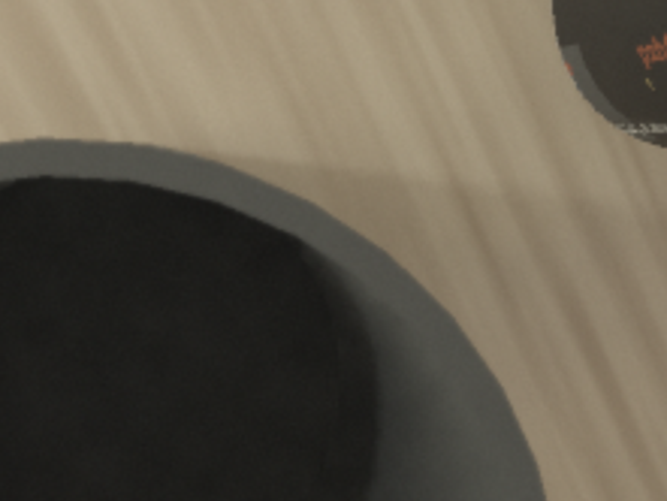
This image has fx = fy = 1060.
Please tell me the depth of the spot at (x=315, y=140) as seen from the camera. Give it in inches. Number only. 7.6
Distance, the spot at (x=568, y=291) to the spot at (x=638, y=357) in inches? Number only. 0.7
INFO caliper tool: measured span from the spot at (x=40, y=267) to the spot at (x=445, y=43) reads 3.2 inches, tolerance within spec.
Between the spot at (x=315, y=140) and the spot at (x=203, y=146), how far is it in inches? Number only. 0.8
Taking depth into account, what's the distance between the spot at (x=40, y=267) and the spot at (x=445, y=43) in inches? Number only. 3.2
